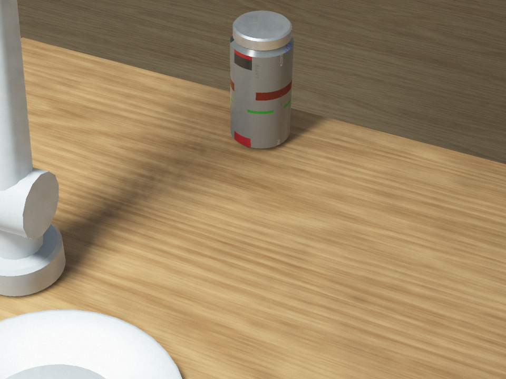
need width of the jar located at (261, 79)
6.7 centimeters
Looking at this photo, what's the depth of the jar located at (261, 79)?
100.7 centimeters
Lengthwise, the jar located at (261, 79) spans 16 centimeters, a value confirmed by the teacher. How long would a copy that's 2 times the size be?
32 centimeters
